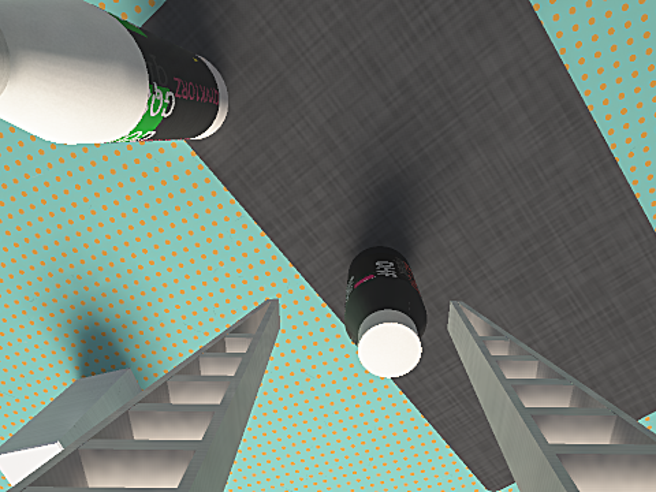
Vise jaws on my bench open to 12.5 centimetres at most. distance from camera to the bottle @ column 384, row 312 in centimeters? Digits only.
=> 17.4
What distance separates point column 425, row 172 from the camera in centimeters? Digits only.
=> 23.2
